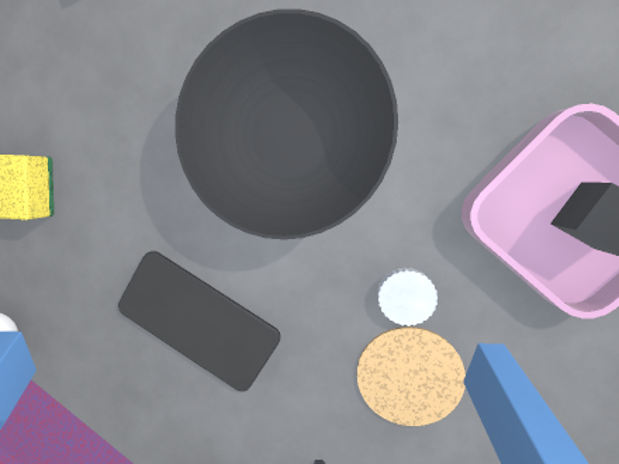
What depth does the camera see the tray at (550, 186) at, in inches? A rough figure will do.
15 inches

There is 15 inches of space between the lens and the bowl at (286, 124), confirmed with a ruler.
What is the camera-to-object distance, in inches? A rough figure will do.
15 inches

